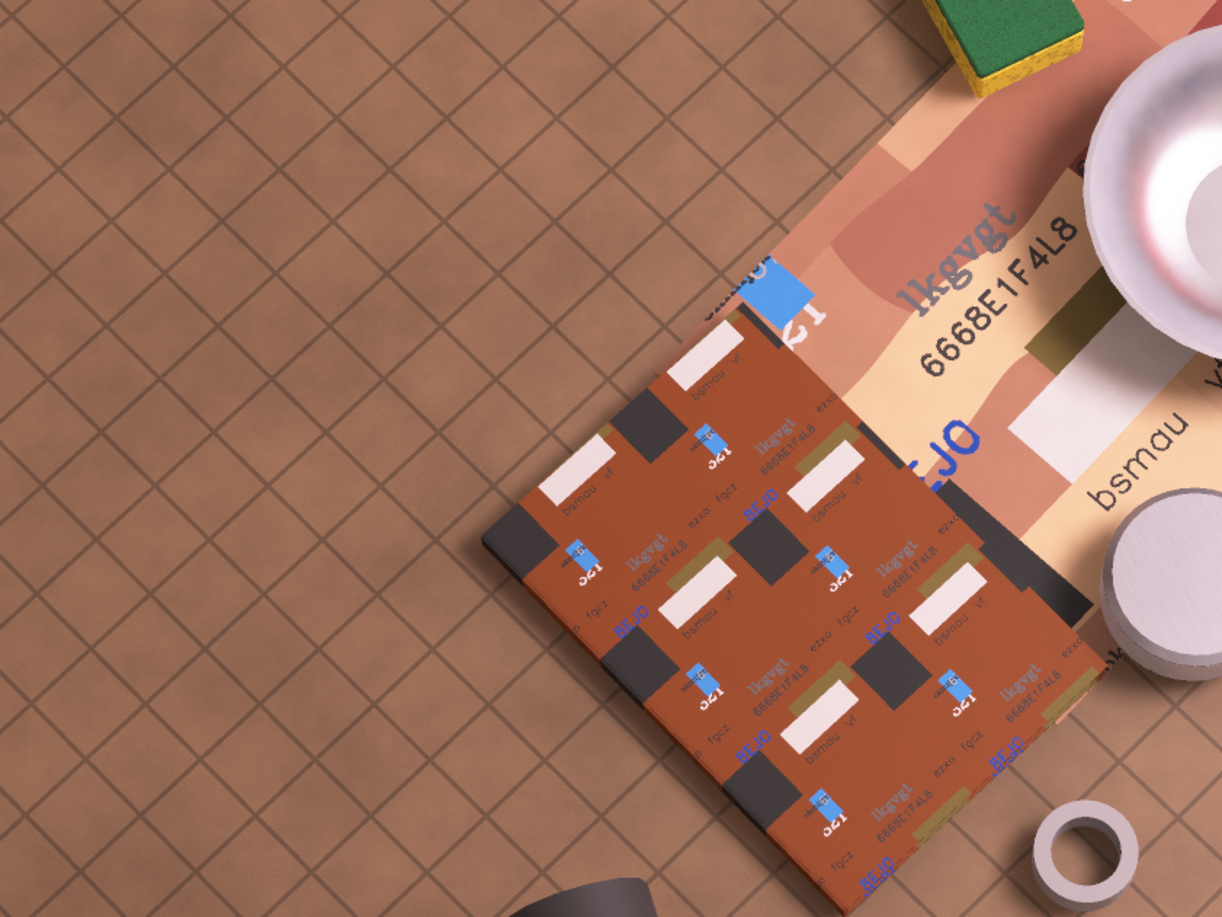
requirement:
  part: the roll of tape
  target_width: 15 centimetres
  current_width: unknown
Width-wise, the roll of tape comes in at 5 centimetres.
